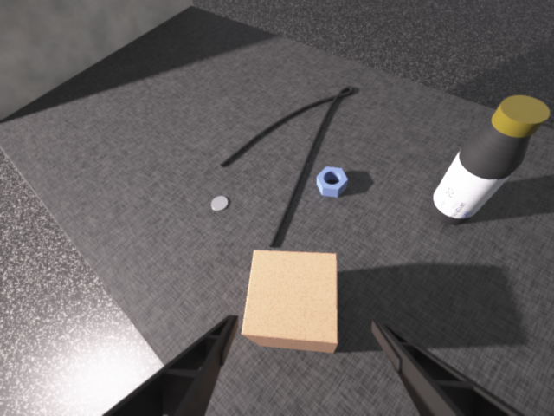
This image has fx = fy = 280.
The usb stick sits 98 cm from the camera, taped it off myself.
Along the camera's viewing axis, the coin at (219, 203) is 36 cm out.
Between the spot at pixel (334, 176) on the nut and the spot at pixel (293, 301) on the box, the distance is 19 cm.
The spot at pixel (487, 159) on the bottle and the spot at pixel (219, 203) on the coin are 28 cm apart.
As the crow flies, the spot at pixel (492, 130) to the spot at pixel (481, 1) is 248 cm.
